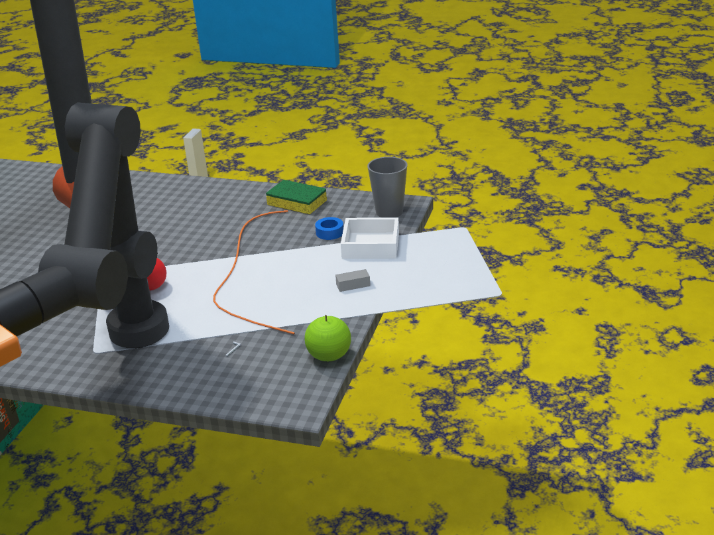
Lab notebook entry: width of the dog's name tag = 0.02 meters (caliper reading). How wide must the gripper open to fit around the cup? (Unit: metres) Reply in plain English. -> 0.06 meters wide.
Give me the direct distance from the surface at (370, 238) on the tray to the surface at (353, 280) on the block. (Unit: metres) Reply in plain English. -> About 0.17 meters.
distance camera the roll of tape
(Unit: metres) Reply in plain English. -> About 1.75 meters.
